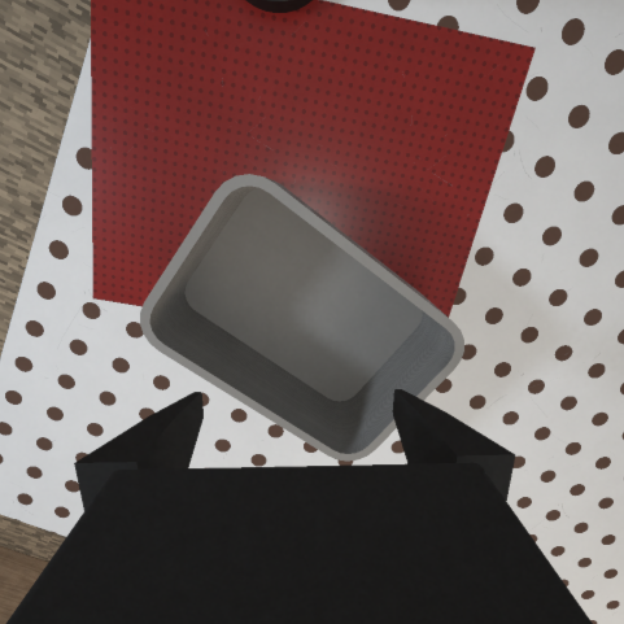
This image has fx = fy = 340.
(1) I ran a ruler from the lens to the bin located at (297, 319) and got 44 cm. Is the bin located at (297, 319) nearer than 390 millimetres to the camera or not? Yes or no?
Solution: No.
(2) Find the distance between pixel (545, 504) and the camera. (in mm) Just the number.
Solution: 558
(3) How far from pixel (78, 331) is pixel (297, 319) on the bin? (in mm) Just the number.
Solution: 290
